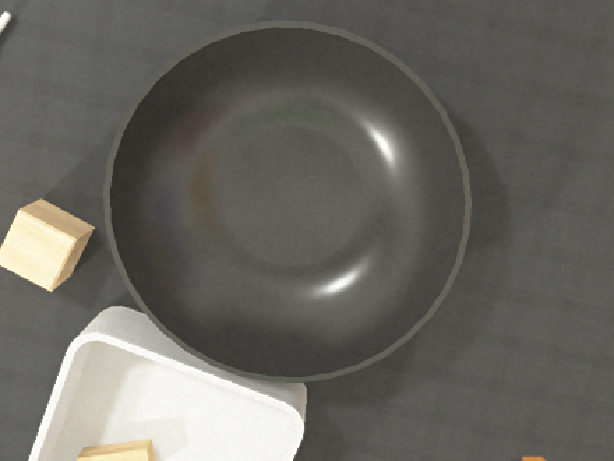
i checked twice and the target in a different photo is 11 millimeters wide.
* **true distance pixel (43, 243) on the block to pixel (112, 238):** 40 millimeters.
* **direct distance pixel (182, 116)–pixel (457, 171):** 134 millimeters.
